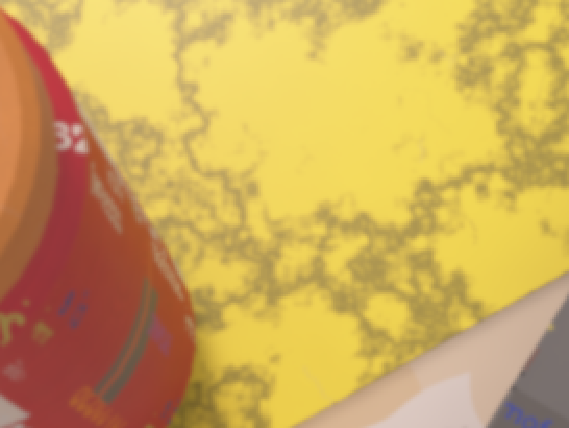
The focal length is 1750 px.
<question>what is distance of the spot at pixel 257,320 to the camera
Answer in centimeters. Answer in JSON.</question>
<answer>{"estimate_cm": 35.2}</answer>
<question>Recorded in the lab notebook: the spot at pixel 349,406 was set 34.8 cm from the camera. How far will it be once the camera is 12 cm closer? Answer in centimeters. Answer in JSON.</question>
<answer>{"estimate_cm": 22.8}</answer>
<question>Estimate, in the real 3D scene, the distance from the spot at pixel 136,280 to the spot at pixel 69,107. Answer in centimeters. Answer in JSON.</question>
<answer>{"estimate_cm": 4.6}</answer>
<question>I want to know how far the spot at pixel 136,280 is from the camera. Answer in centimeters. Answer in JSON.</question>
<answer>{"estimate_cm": 28}</answer>
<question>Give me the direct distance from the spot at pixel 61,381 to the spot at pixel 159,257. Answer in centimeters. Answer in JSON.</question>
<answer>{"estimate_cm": 4.6}</answer>
